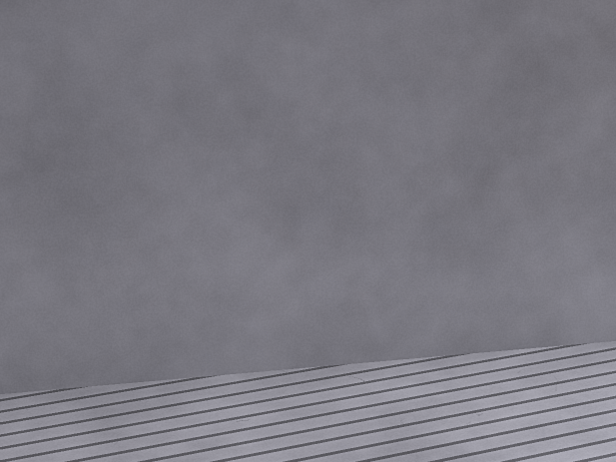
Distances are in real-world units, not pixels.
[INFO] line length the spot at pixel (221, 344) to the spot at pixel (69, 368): 7.2 centimeters
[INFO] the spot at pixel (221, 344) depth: 70.8 centimeters
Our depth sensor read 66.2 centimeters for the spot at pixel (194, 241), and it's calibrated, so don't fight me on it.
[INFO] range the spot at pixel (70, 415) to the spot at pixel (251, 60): 17.2 centimeters
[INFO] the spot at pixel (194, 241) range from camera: 66.2 centimeters
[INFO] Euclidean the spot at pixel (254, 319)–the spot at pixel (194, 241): 4.8 centimeters
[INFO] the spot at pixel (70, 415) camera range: 64.3 centimeters
